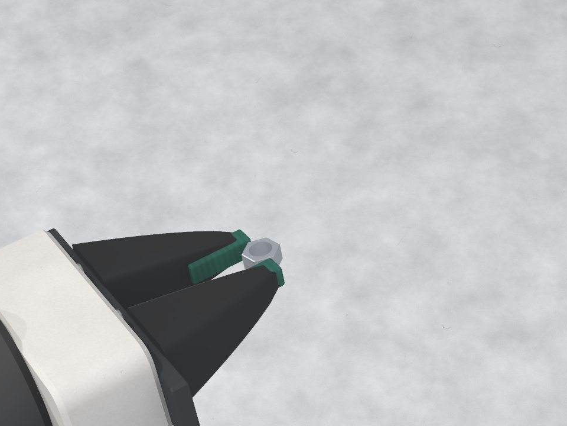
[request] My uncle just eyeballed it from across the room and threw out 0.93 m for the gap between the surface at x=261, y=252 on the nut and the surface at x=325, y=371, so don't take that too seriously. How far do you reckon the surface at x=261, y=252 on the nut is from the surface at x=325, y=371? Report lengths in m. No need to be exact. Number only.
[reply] 1.12
